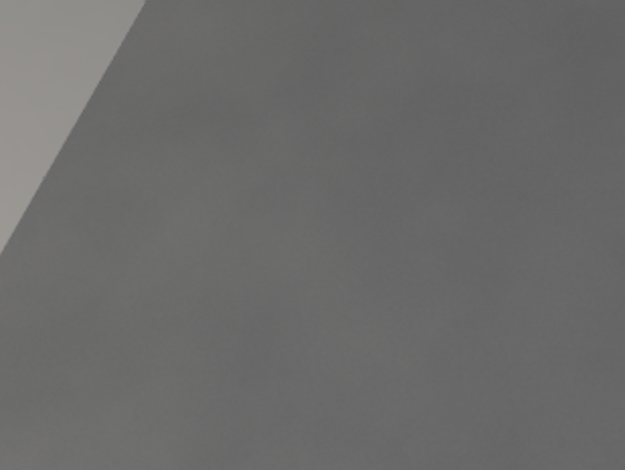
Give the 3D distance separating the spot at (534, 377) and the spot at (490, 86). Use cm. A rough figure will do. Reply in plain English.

About 8 cm apart.

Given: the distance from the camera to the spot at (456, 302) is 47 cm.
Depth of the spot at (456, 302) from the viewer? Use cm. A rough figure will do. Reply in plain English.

You said it's 47 cm.

